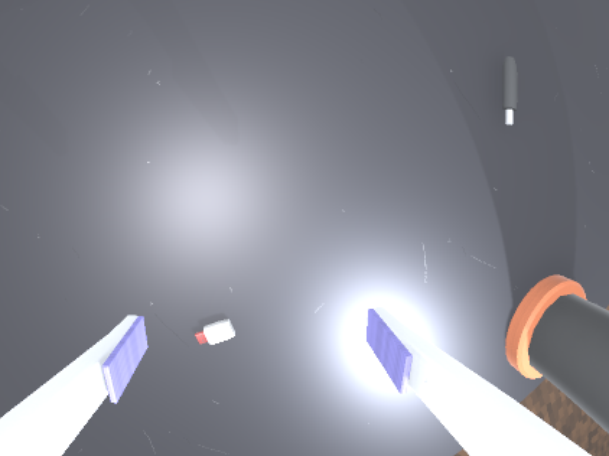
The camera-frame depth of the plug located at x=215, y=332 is 8.3 in.
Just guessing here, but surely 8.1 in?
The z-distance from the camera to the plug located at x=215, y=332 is 8.3 in.
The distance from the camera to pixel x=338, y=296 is 8.8 in.
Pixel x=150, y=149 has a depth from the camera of 7.5 in.
